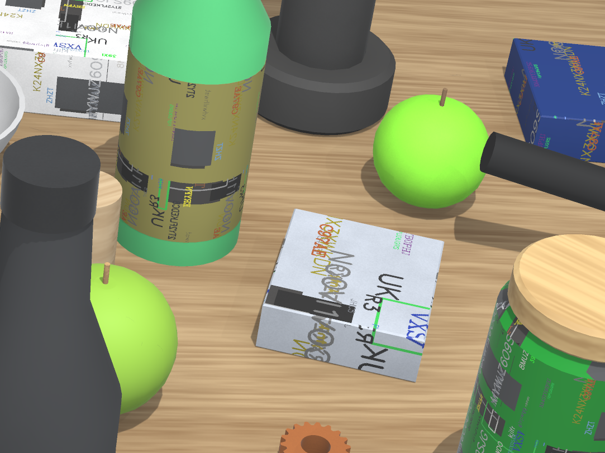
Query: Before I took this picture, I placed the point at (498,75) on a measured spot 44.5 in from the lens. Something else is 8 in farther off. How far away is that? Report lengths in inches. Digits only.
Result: 52.5
